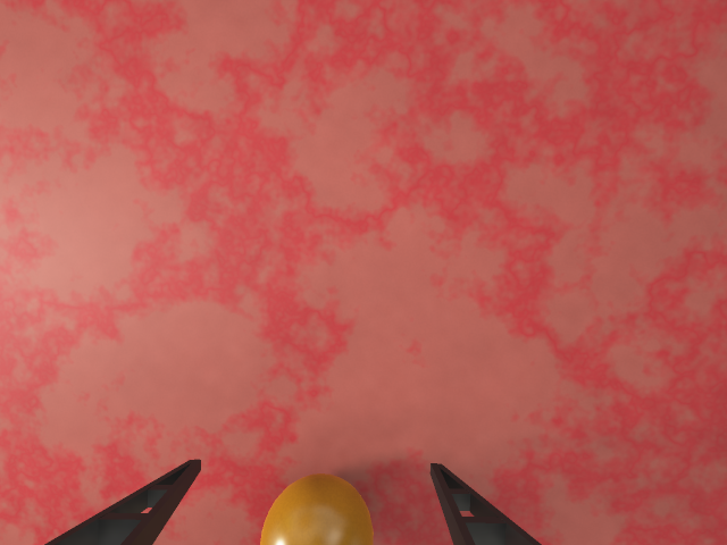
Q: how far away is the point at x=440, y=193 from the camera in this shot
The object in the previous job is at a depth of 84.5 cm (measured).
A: 13.6 cm
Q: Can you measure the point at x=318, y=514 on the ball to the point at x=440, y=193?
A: 12.4 cm
